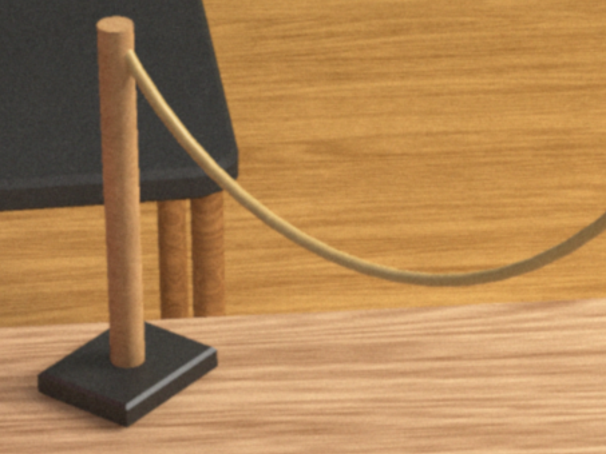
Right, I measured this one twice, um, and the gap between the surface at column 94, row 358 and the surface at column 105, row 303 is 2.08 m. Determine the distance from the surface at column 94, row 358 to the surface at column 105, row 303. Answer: 2.08 m
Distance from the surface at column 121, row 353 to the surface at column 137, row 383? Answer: ~0.03 m
